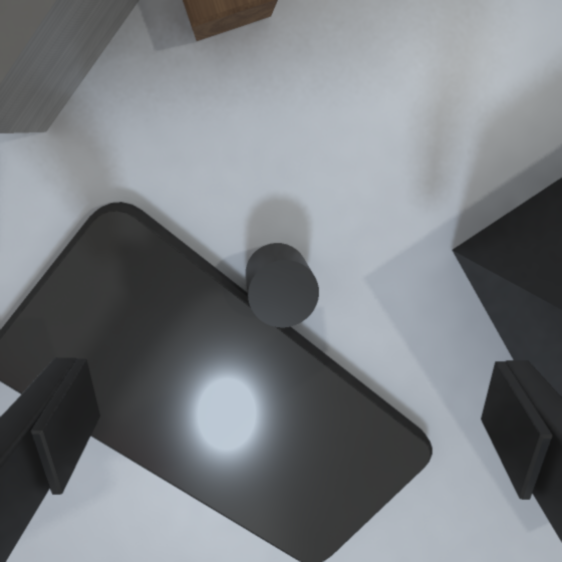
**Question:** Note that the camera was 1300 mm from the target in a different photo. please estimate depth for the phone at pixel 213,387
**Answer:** 173 mm.

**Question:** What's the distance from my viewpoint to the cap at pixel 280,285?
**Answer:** 149 mm.

